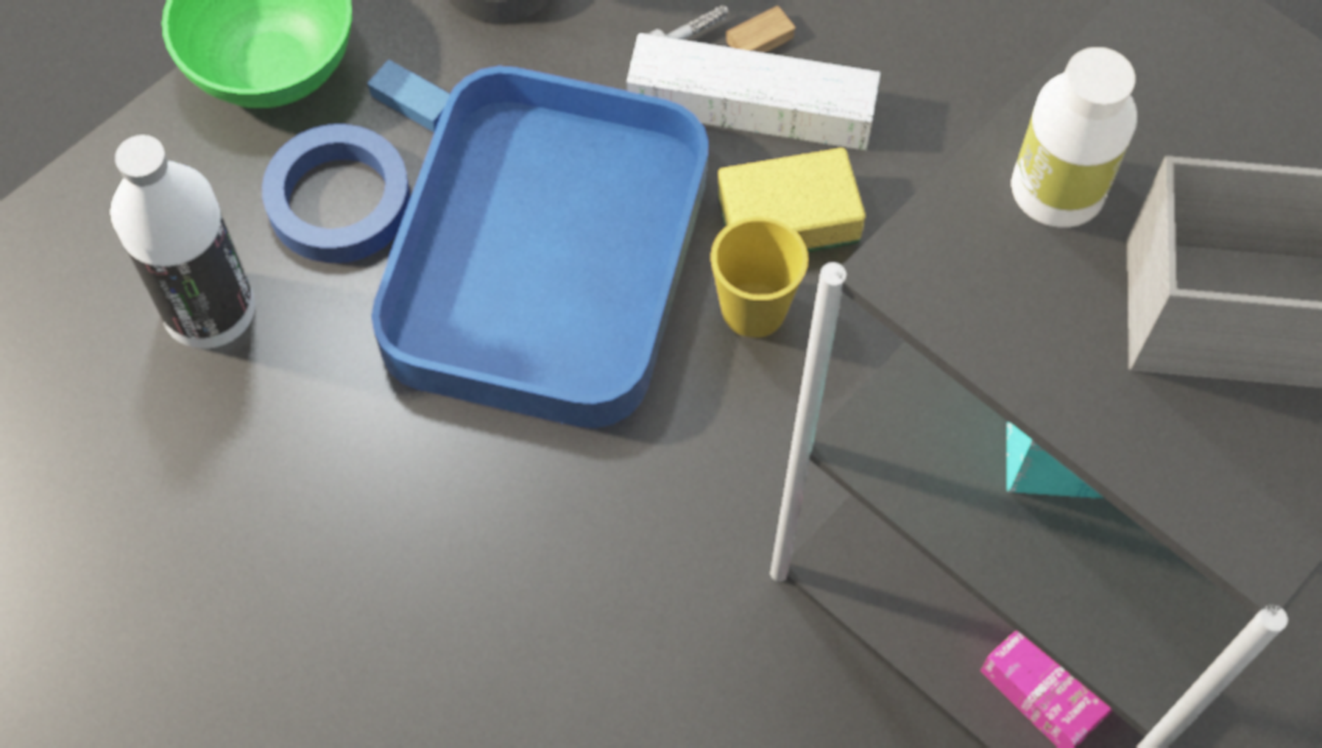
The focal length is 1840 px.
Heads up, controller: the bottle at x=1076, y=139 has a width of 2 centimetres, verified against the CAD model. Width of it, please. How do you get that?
True span = 2.0 cm (as stated)
So the width is 2.0 cm.
